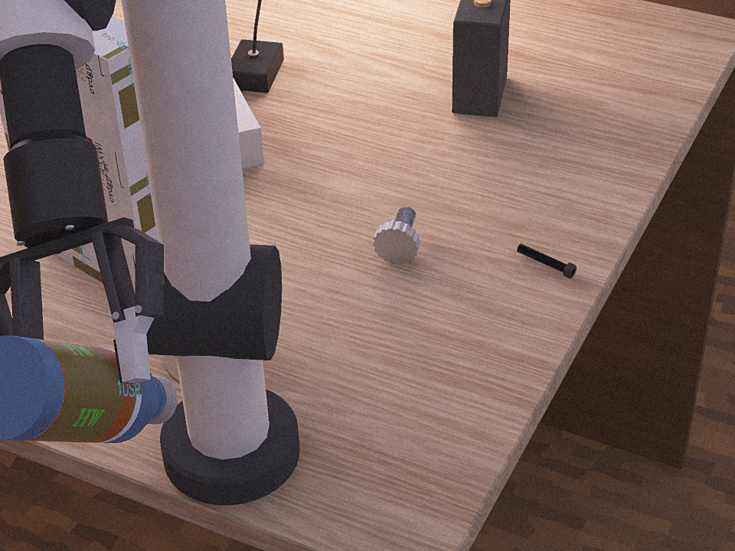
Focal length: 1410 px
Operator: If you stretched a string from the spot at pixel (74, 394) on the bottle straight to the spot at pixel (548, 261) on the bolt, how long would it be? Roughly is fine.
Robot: 31 inches.
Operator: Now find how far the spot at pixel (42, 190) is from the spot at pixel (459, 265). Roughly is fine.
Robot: 28 inches.
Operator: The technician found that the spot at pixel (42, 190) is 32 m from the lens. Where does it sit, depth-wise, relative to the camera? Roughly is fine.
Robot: About 32 inches, going by the photo. Is 32 m a typo?
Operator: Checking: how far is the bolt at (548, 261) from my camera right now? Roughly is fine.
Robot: 57 inches.
